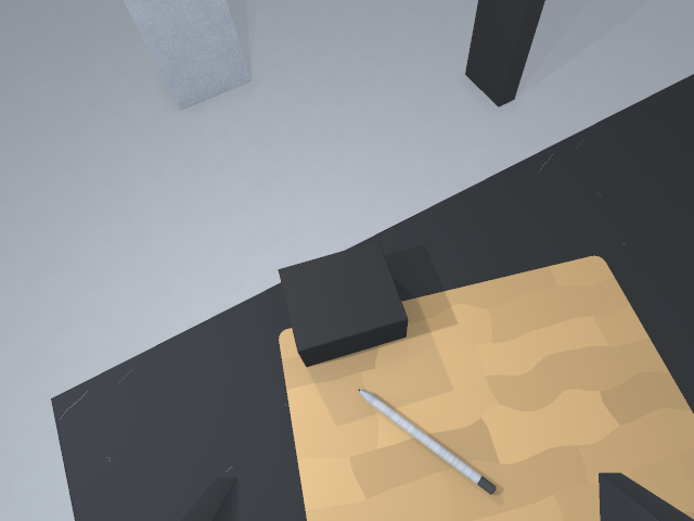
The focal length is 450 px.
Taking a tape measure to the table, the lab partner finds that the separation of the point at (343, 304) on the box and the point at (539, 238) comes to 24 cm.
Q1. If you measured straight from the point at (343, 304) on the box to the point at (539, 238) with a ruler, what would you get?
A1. 24 cm

